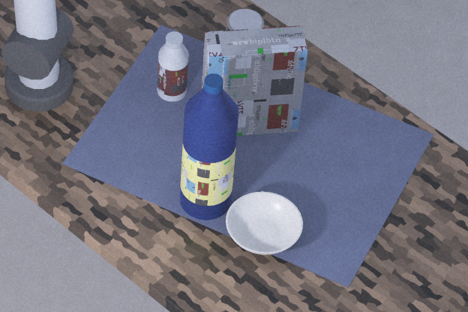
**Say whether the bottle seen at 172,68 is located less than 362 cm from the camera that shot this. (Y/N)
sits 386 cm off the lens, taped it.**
N

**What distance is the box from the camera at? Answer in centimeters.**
375 cm

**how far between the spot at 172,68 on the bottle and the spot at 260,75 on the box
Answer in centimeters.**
19 cm

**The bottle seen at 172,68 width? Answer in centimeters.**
6 cm

